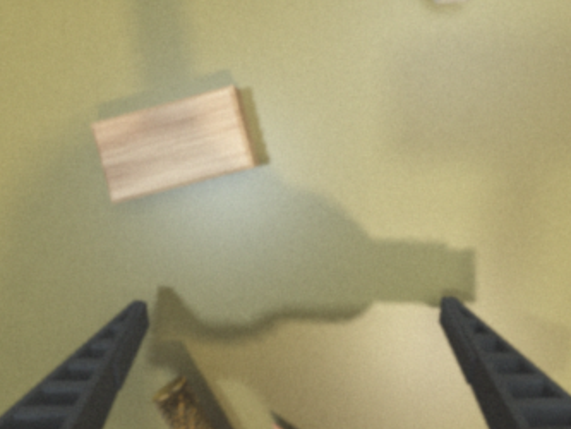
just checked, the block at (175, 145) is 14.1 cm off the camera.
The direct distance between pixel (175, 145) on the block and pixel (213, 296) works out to 5.3 cm.
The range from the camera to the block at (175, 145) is 14.1 cm.
